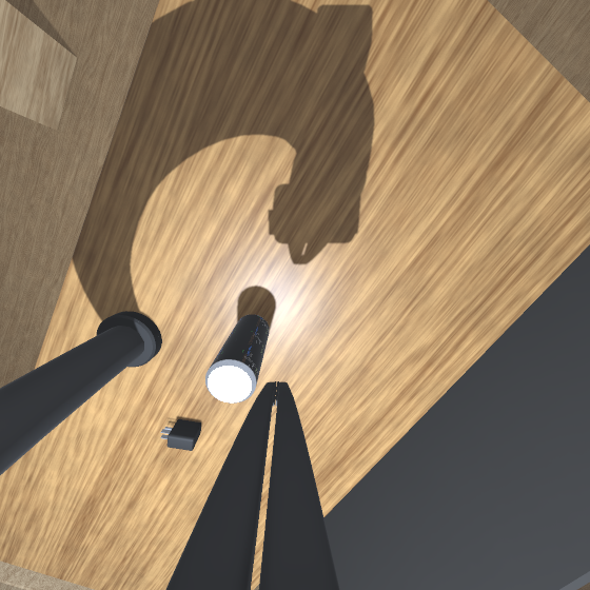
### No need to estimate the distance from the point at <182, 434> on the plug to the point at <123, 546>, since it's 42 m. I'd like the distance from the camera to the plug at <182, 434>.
Somewhere near 37.2 cm.

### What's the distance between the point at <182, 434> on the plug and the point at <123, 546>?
That 42 m doesn't fit this picture. I'd estimate 41.7 cm.

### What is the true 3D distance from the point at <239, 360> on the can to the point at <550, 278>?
~46.7 cm

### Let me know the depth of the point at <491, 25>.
I'd say 24.8 cm.

